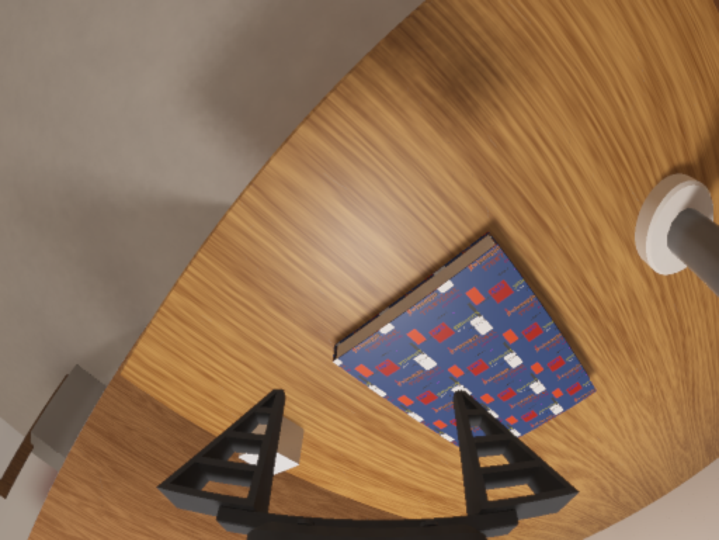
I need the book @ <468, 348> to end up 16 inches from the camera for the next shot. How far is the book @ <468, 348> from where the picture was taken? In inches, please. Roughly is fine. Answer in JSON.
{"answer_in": 11}
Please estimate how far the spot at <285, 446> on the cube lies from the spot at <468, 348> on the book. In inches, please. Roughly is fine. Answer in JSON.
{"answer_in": 8}
